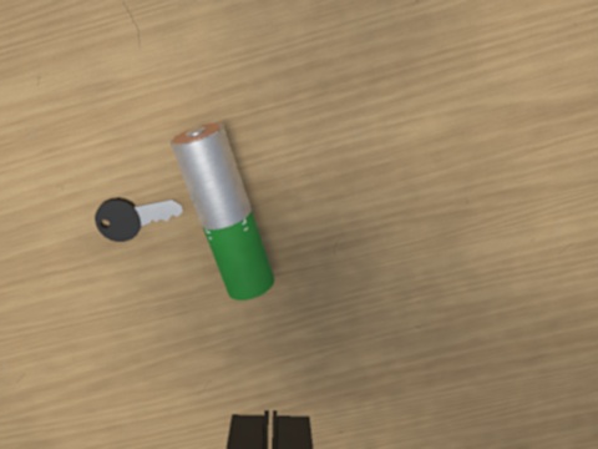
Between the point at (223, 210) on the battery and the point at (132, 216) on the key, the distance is 1.7 in.
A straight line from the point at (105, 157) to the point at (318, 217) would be 3.6 in long.
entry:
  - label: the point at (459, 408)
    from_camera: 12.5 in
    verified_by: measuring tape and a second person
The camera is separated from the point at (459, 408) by 12.5 in.
